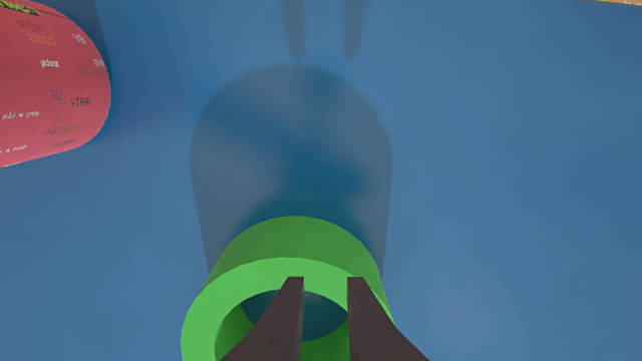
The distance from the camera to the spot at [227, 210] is 19 cm.
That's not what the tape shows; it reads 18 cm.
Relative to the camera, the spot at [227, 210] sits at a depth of 18 cm.
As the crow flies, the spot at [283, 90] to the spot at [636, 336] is 27 cm.
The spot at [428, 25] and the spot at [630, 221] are 16 cm apart.
